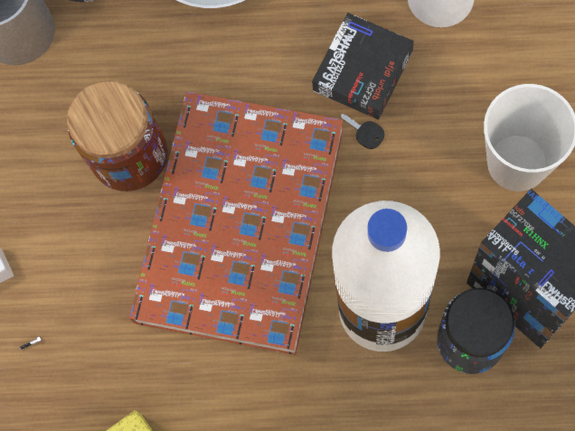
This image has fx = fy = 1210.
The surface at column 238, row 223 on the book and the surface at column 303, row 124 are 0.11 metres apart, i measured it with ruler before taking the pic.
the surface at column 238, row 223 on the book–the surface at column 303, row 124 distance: 0.11 metres
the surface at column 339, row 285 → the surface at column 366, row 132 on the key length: 0.26 metres
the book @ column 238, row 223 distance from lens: 1.09 metres
